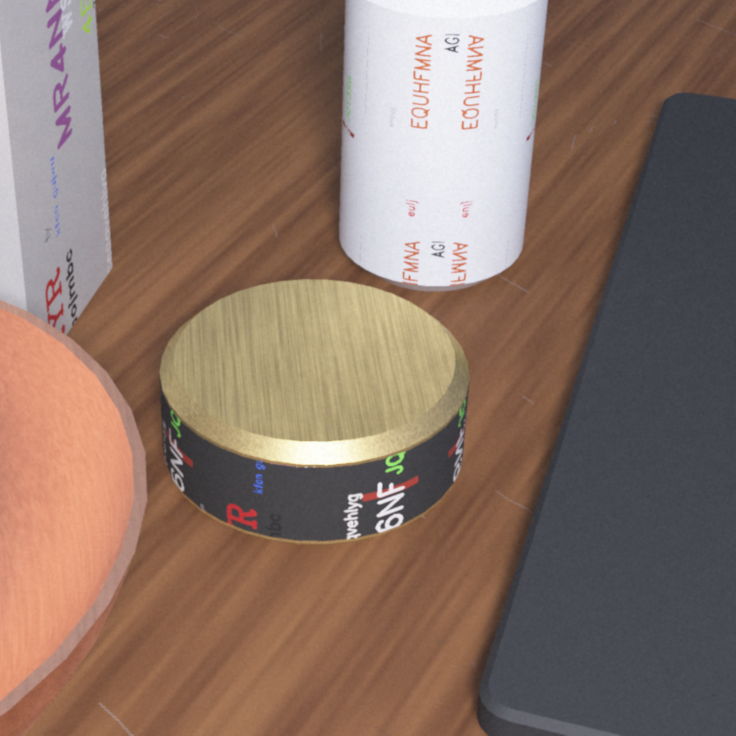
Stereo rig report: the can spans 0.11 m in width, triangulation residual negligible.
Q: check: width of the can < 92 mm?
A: No
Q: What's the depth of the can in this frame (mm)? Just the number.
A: 593
